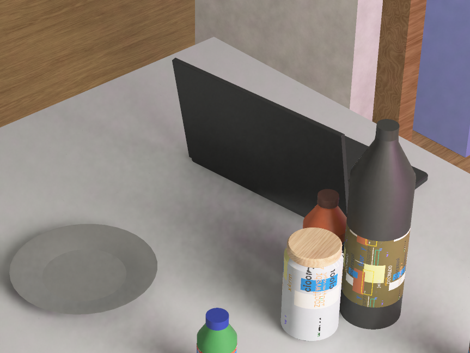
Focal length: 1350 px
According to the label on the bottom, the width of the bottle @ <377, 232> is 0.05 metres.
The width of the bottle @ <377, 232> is 0.05 metres.
